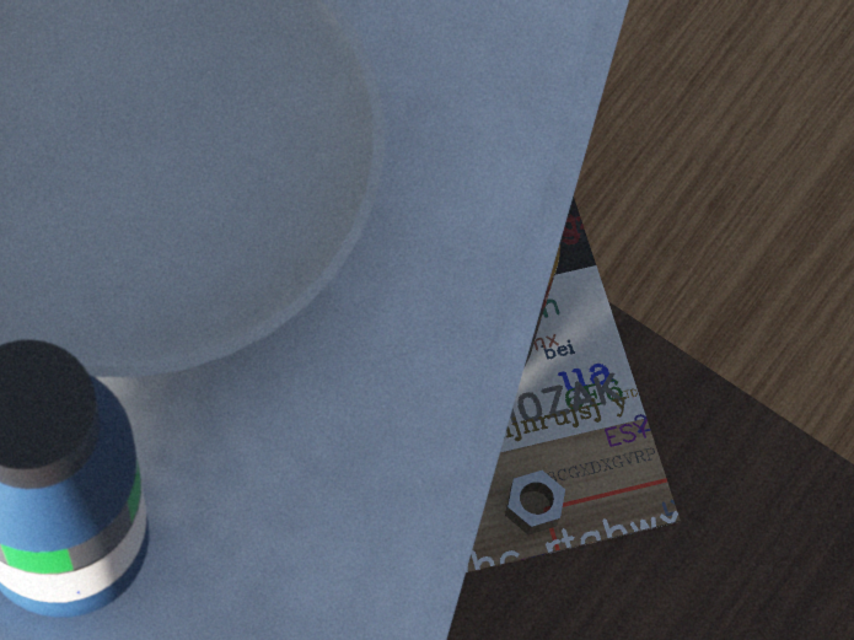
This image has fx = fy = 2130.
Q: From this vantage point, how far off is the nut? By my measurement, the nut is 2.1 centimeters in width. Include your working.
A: Actual span ≈ 2.1 cm, as given
Edge pixels: (508, 497), (560, 507)
Span in the image = √((560 − 508)² + (507 − 497)²) = 53 px
Distance from the camera = focal length × actual span ÷ span in the image = 2130 × 2.1 ÷ 53 = 84.4 cm
